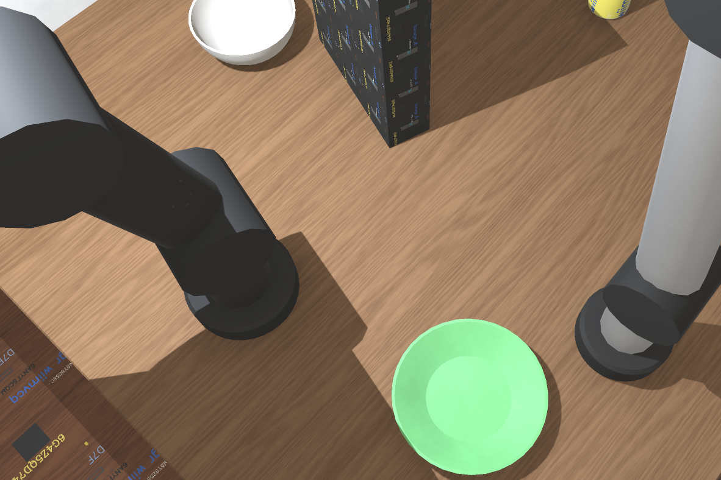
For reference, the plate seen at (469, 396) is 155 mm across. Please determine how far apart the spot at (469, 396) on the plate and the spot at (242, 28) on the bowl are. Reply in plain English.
Straight-line distance, the spot at (469, 396) on the plate to the spot at (242, 28) on the bowl: 561 mm.
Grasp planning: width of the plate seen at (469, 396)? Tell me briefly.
Width-wise, the plate seen at (469, 396) comes in at 155 mm.
